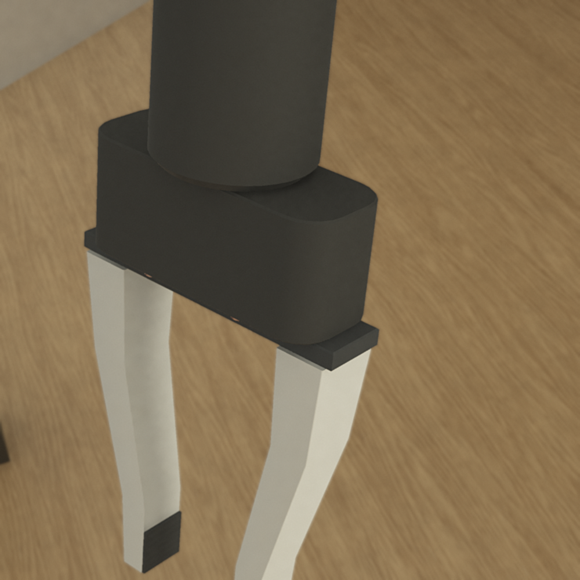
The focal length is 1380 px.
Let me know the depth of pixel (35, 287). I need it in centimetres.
244.8 centimetres

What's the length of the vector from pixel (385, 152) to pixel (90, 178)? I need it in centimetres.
59.1 centimetres

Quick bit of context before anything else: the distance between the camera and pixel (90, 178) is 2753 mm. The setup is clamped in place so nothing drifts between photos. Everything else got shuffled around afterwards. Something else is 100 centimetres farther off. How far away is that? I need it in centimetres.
375.3 centimetres

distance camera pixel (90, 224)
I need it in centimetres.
260.3 centimetres

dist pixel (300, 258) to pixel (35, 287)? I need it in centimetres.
213.8 centimetres

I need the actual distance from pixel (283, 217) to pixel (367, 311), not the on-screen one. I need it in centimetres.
190.3 centimetres

